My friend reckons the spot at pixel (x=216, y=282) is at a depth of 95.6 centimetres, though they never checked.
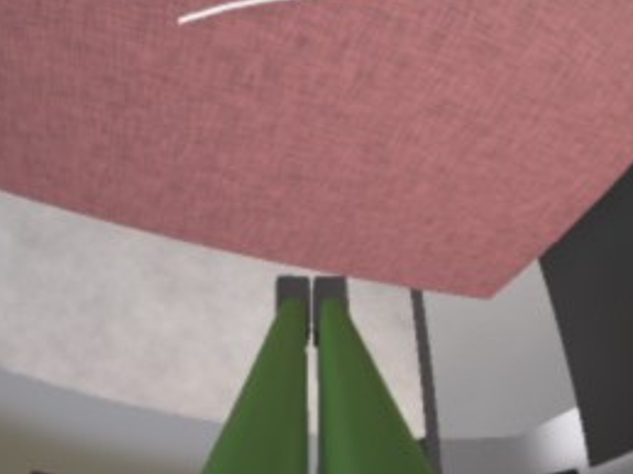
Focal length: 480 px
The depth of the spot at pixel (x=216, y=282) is 72.7 centimetres.
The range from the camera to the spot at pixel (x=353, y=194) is 44.9 centimetres.
